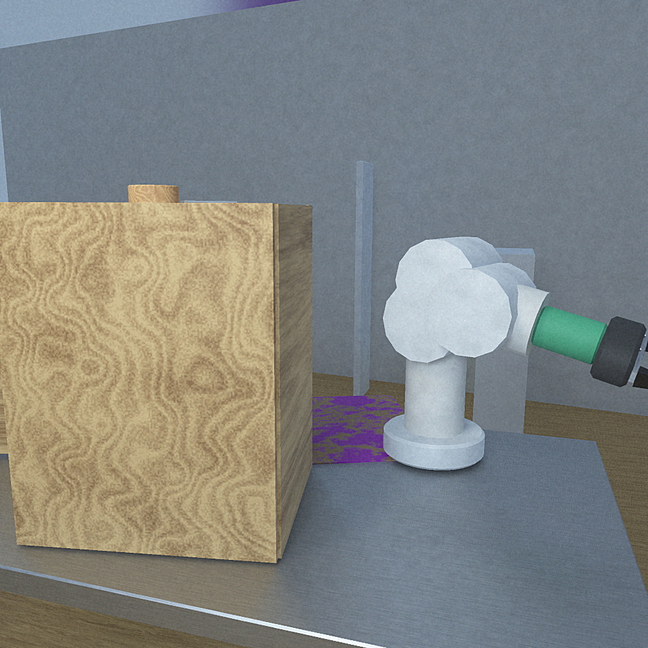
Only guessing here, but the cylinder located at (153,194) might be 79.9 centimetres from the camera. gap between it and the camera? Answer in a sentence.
The z-distance from the camera to the cylinder located at (153,194) is 66 centimetres.
